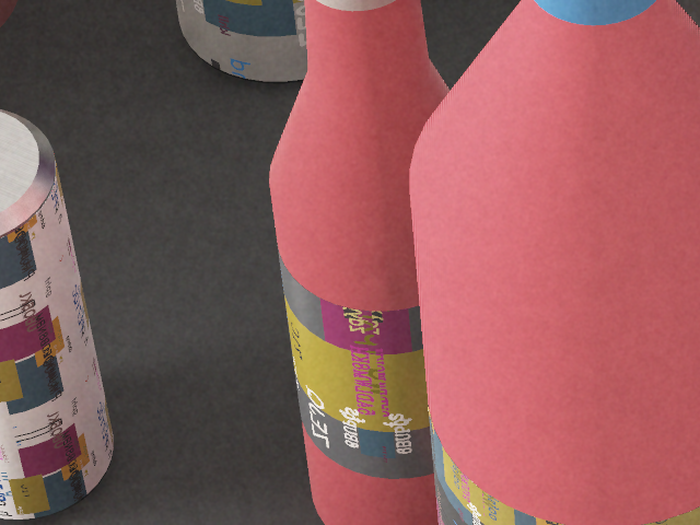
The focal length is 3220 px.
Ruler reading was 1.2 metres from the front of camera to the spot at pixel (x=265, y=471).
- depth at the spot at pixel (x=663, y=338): 0.876 metres
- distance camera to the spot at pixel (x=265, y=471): 1.2 metres
